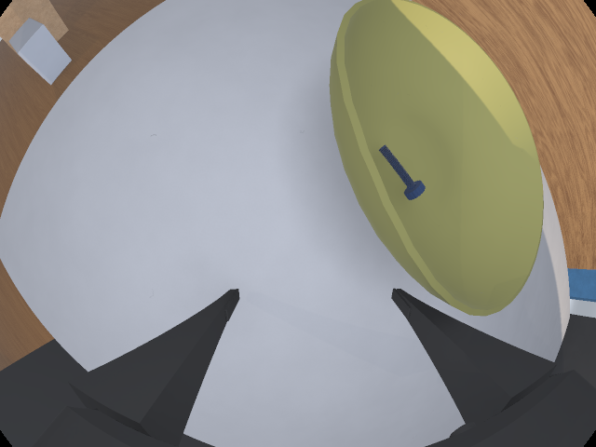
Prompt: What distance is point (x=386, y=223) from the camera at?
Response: 67 millimetres

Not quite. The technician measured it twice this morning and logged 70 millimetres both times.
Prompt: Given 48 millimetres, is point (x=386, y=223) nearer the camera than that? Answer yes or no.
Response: no

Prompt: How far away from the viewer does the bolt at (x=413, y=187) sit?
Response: 135 millimetres

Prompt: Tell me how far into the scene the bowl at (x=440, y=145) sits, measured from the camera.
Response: 160 millimetres

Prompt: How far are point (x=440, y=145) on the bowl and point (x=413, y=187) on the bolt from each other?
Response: 69 millimetres

